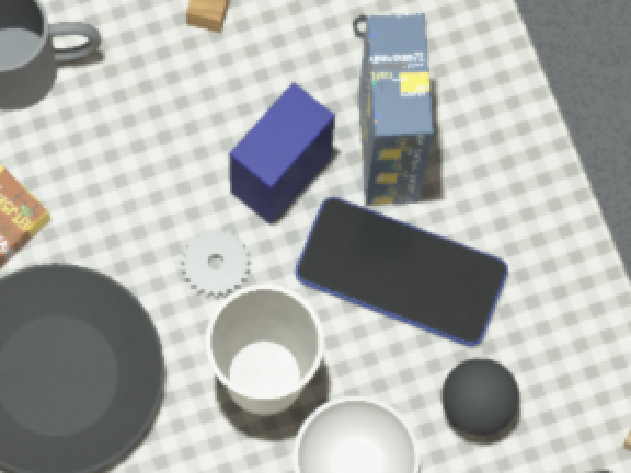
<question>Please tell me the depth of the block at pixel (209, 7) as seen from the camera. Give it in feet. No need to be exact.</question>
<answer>Approximately 6 feet.</answer>
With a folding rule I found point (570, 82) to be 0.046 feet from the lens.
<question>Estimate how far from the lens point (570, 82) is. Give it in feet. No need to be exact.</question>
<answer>About 9 feet, going by the photo. Is 0.046 feet a typo?</answer>
